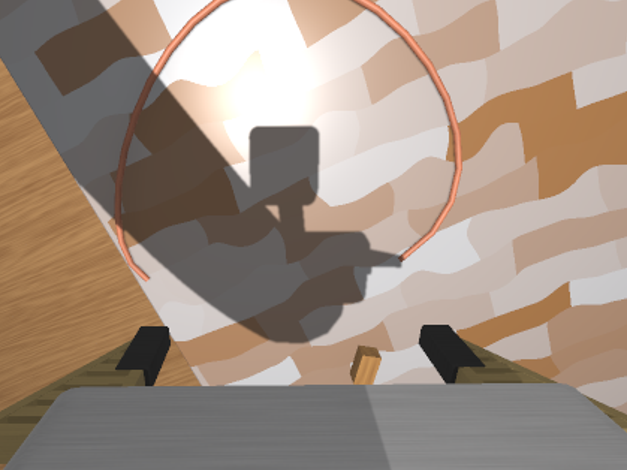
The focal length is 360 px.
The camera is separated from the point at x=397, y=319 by 35.9 cm.
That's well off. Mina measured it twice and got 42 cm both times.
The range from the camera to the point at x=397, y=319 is 42 cm.
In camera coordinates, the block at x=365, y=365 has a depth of 40.9 cm.
